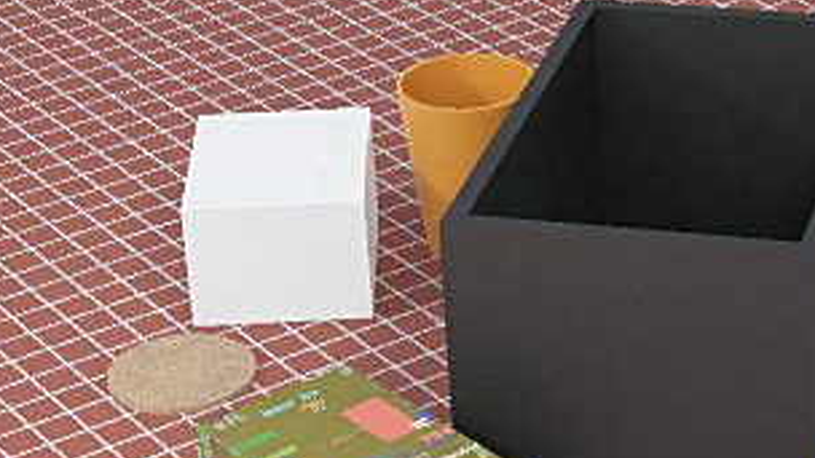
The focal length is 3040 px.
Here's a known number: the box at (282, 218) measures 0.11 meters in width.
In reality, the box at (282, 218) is 0.11 meters wide.
